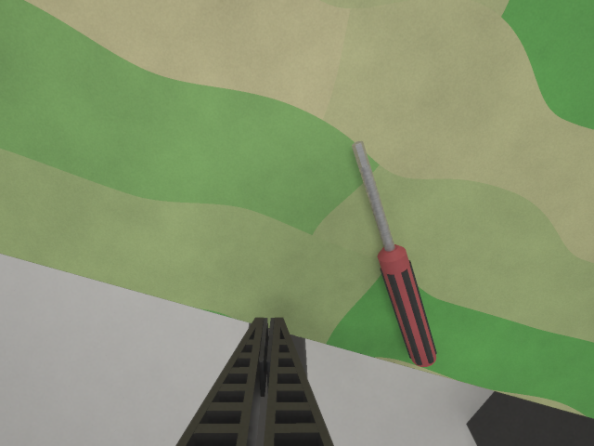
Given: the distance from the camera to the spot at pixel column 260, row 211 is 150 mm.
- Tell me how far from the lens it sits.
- 150 mm
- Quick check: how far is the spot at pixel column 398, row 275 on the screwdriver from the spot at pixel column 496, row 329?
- about 78 mm
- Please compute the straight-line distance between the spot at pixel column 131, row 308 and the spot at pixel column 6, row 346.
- about 490 mm
